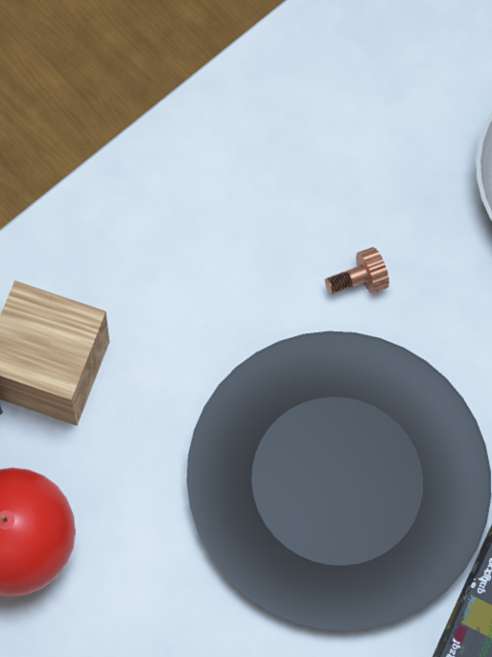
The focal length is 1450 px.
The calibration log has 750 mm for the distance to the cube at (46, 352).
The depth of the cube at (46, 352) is 750 mm.
